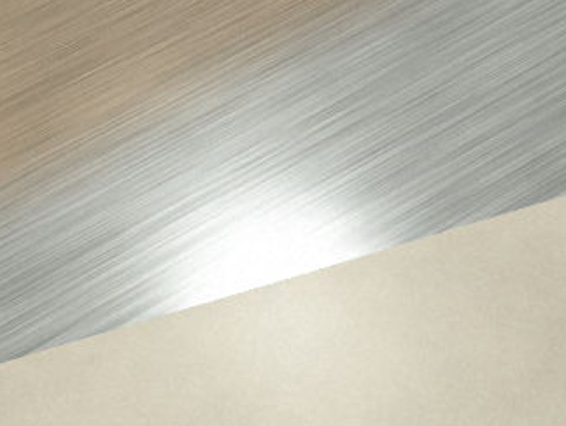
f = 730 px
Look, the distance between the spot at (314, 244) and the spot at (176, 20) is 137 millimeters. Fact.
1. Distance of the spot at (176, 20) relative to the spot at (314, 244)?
137 millimeters
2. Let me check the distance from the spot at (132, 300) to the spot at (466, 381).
94 millimeters
